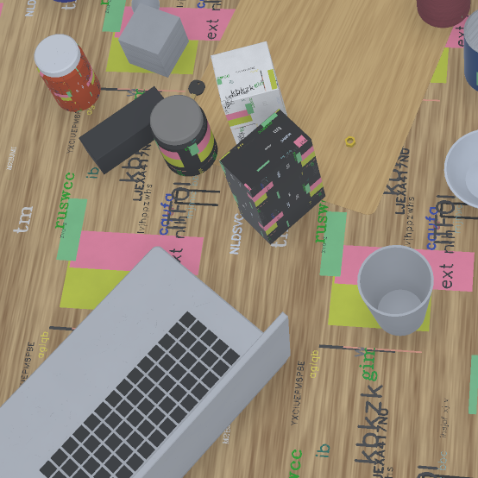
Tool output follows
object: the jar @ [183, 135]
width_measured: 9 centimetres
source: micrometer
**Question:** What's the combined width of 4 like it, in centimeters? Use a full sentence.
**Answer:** Going by the figure you gave, it's 36 centimetres.

